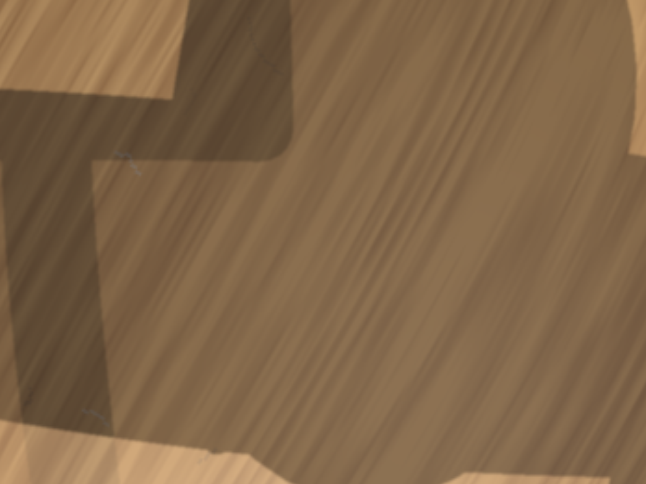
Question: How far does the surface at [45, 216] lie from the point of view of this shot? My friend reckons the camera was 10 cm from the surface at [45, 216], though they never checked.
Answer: 11.3 cm

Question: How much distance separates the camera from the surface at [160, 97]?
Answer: 11.5 cm

